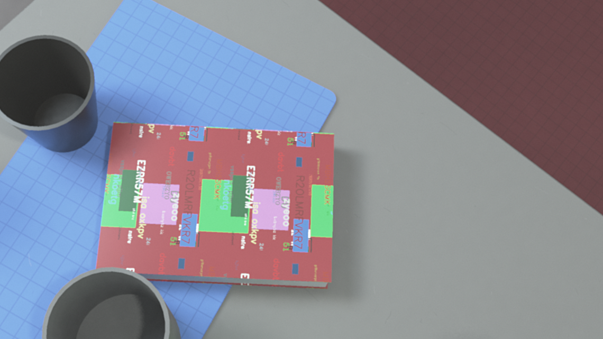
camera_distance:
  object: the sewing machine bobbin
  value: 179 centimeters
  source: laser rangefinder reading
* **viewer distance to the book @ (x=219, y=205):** 63 centimeters
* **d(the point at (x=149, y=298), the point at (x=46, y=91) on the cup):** 20 centimeters
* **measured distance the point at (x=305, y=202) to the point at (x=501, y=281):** 18 centimeters
